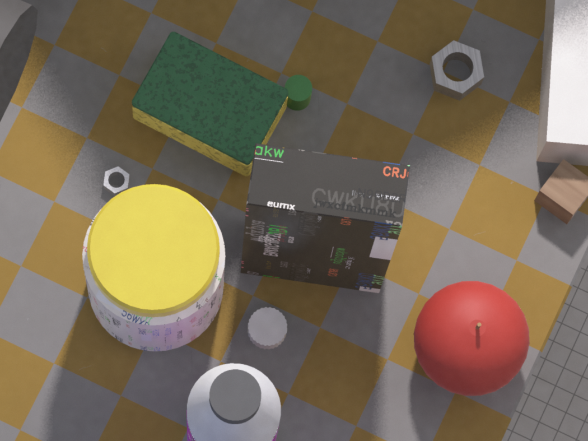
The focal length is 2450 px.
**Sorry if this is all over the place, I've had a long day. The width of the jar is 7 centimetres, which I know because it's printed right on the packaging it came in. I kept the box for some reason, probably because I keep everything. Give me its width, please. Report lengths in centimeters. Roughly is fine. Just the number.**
7

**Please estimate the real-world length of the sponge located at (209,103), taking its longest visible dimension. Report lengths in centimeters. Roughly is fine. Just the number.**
7

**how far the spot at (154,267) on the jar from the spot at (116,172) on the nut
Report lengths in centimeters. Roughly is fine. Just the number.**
11

